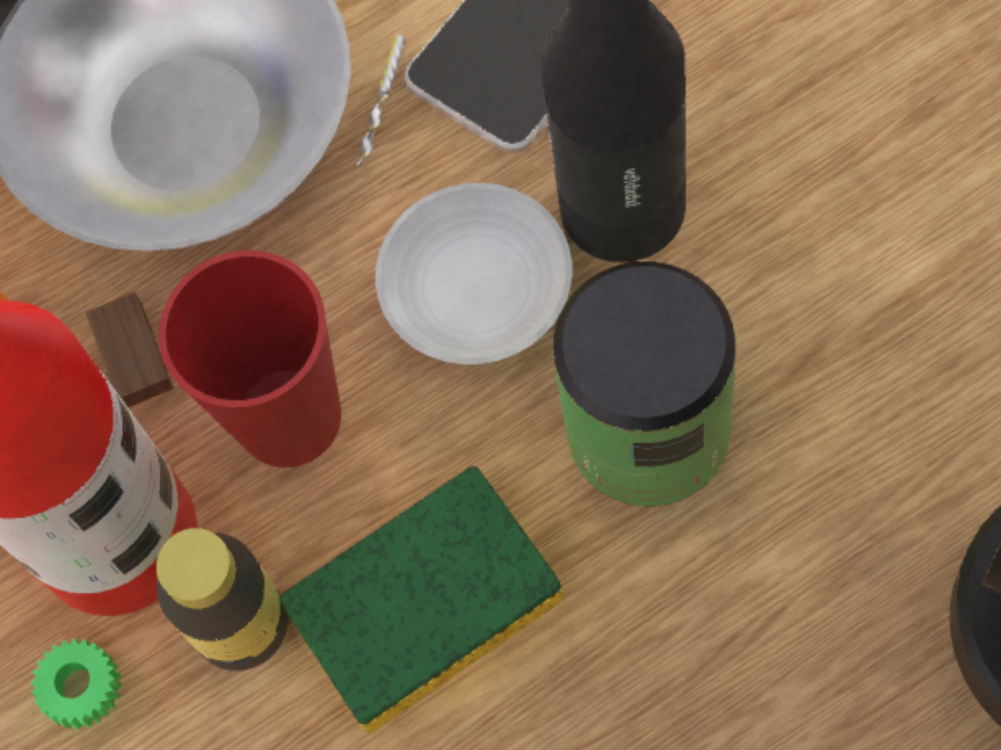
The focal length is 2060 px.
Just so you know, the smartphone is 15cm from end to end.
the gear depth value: 91cm.
